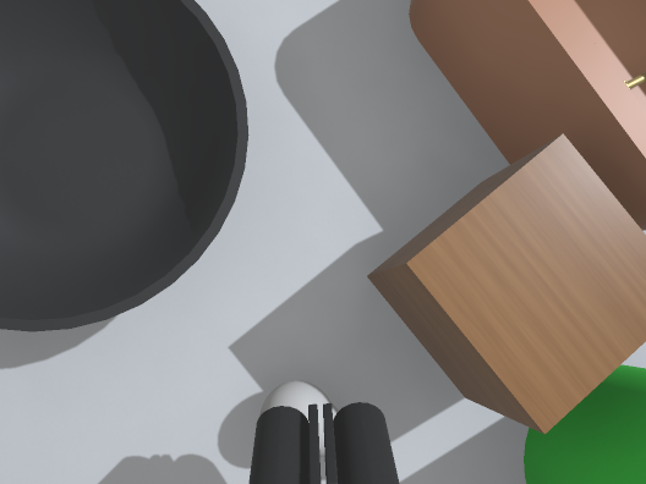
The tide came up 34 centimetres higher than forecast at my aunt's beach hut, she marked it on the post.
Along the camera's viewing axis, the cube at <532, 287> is 13.1 centimetres out.
